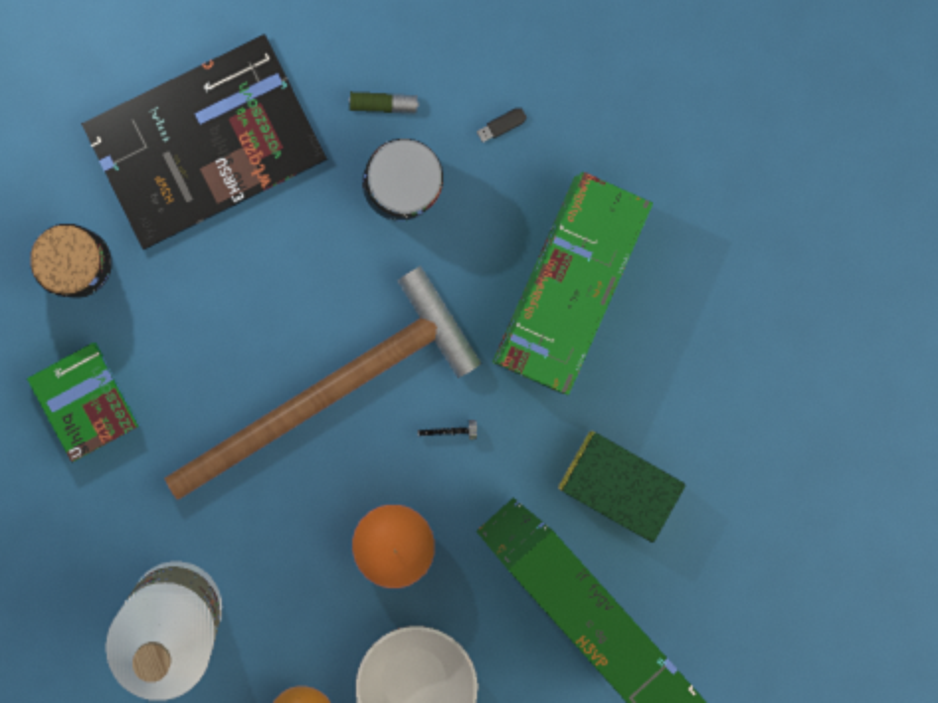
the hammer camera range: 1.87 m.
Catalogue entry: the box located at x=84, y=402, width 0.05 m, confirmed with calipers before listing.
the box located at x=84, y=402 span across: 0.05 m.
